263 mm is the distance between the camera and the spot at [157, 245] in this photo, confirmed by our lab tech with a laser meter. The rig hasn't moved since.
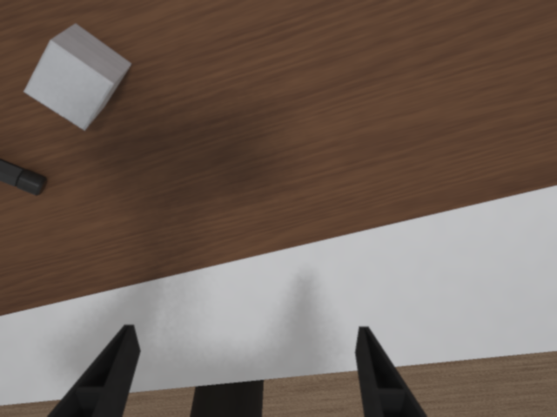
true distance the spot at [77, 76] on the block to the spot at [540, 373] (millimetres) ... 2407
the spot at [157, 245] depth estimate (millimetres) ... 263
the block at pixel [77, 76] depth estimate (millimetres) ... 178
